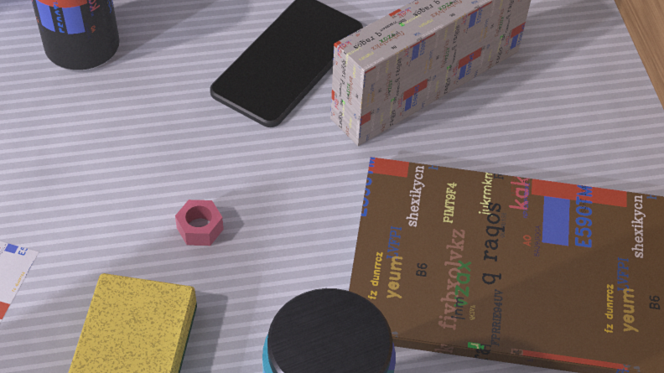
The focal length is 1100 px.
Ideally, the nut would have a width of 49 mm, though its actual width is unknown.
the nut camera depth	869 mm
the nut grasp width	36 mm
